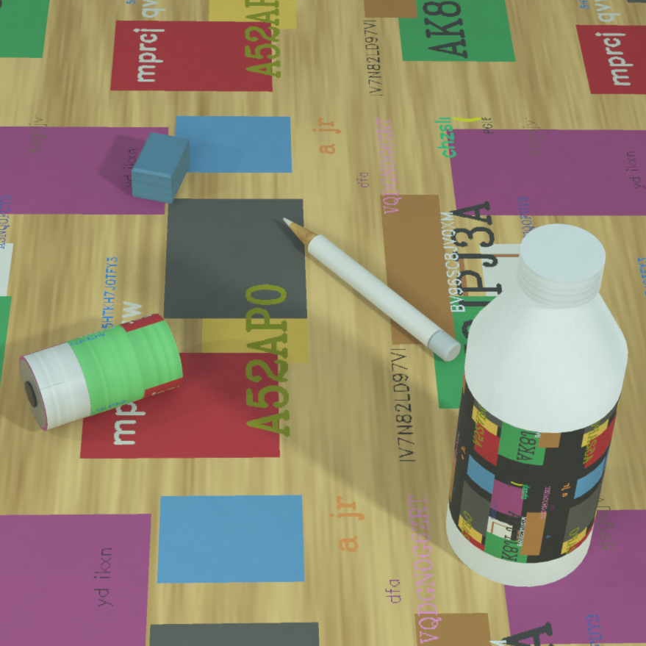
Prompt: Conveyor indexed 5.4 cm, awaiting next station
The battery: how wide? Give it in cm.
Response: 3.2

